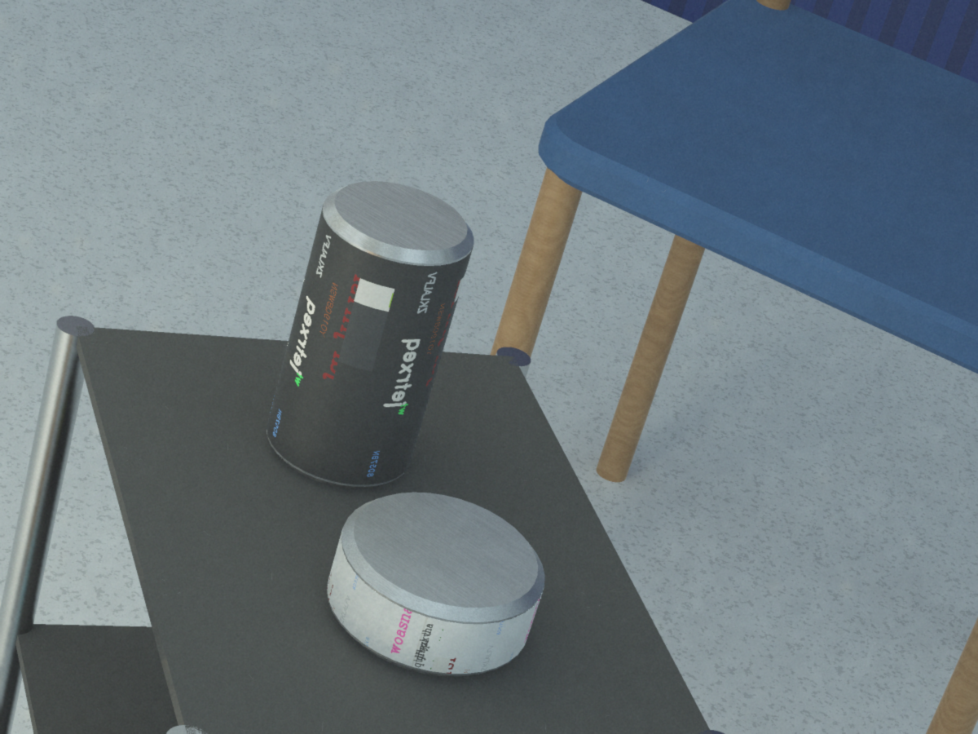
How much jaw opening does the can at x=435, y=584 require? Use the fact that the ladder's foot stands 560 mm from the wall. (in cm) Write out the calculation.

Distance ≈ 98.5 cm
Edges: (335, 551), (533, 617)
Size in the image = √((533 - 335)² + (617 - 551)²) = 209 px
Focal length ≈ 2460 px
True size = distance · size in the image / focal length = 98.5 · 209 / 2460 = 8.4 cm
